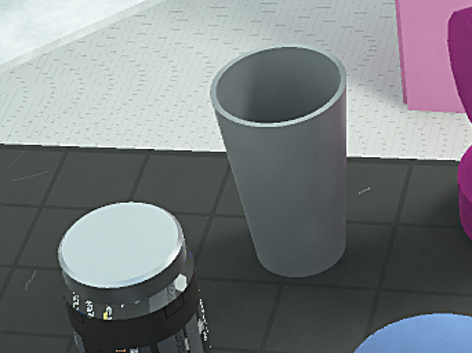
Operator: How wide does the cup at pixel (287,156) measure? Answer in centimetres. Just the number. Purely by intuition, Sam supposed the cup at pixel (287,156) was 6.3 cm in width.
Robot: 5.9
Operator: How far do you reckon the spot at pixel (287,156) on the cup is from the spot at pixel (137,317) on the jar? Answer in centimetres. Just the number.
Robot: 12.4
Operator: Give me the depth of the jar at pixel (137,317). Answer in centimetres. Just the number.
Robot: 81.9
